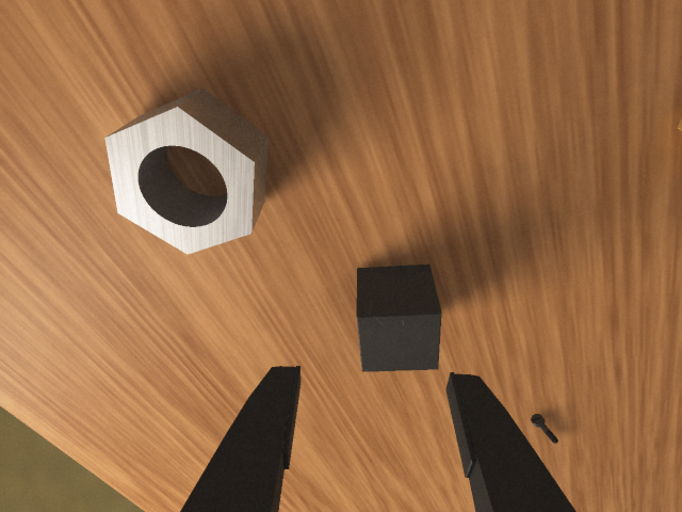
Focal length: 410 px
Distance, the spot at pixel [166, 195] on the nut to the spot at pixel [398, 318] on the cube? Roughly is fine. 8 cm.
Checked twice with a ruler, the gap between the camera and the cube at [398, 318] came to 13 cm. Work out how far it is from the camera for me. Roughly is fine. 13 cm.
